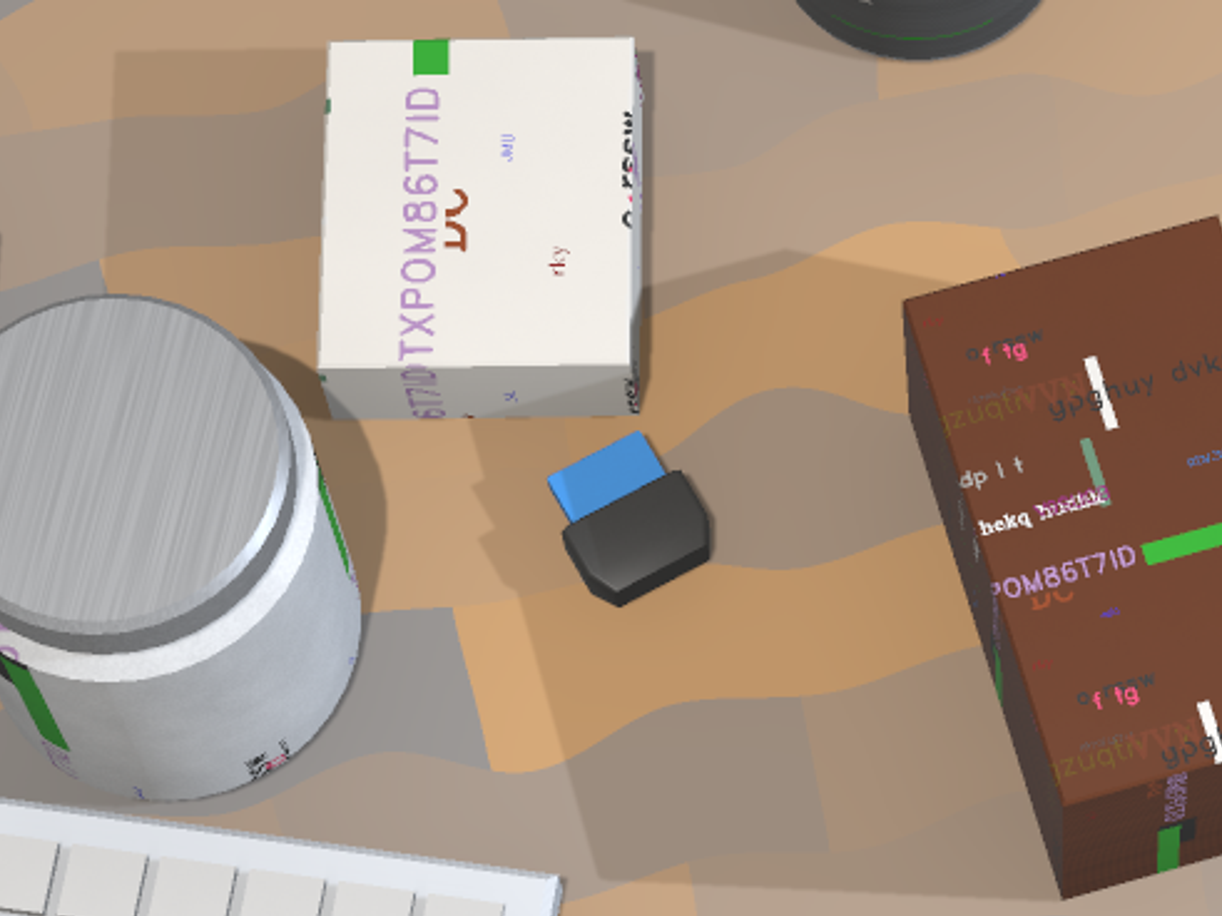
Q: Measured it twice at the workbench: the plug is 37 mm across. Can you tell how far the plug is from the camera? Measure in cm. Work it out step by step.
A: Real size ≈ 3.7 cm (given)
Endpoints: (566, 551), (689, 486)
Apparent size = √((689 − 566)² + (551 − 486)²) = 139 px
Focal length ≈ 5330 px
Depth = focal length × real size ÷ apparent size = 5330 × 3.7 ÷ 139 = 141.9 cm
